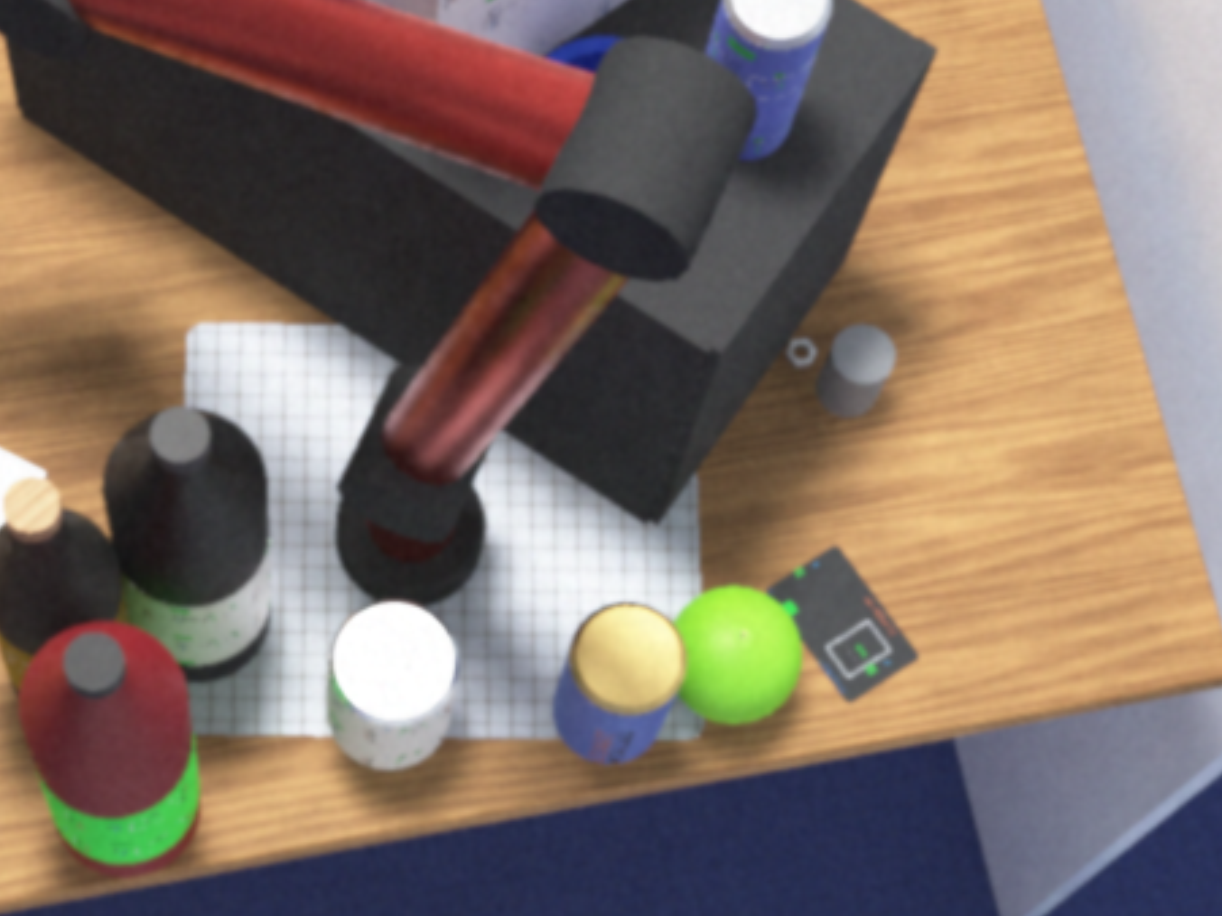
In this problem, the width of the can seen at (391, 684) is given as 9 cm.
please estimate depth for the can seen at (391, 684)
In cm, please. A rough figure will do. 216 cm.
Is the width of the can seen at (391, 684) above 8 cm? Yes.
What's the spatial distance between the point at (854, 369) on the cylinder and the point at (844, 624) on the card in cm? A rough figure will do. 20 cm.
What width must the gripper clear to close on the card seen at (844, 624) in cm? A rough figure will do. 7 cm.
